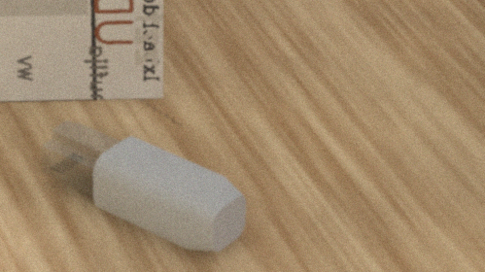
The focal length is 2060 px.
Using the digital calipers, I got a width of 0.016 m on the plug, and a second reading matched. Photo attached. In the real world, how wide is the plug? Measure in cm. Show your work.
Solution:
Real size = 1.6 cm (given)
Answer: 1.6 cm
